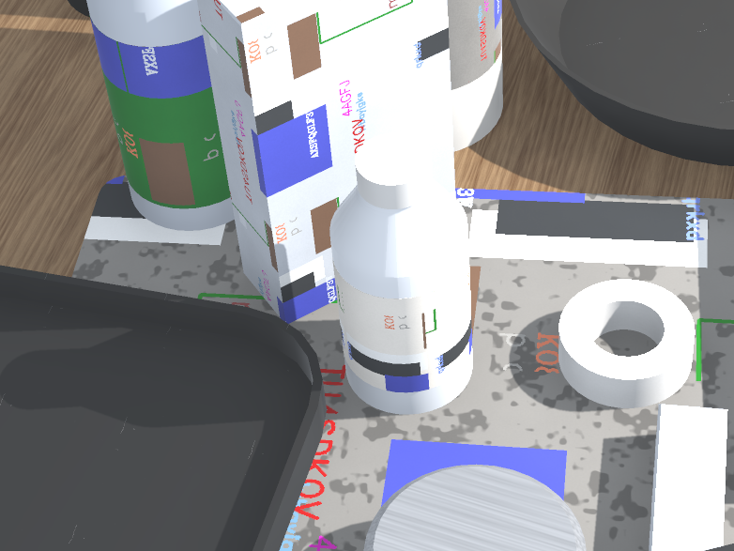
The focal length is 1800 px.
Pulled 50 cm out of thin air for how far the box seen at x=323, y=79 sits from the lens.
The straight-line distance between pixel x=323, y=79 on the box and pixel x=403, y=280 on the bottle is 9 cm.
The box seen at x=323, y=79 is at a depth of 73 cm.
